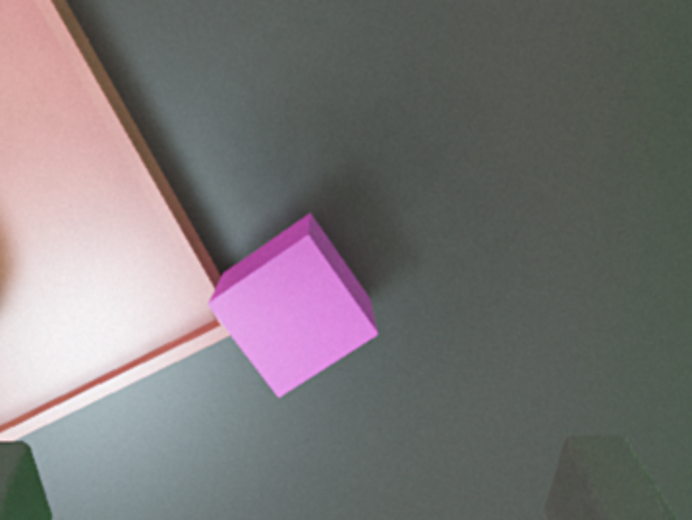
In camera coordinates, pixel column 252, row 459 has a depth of 0.24 metres.
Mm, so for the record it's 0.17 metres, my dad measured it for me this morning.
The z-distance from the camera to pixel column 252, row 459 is 0.17 metres.
